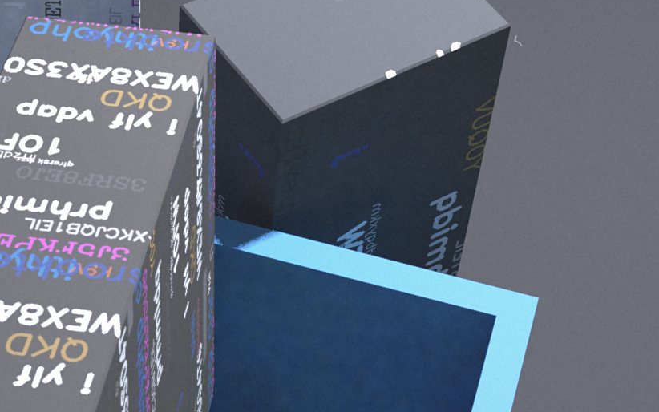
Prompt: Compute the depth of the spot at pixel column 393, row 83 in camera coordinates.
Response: ~0.694 m

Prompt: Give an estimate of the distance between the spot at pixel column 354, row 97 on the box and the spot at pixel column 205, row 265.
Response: ~0.088 m

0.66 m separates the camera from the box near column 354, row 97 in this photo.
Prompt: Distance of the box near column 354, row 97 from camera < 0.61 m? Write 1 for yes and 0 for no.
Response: 0

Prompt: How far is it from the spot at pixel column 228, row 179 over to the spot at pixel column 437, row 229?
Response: ~0.094 m

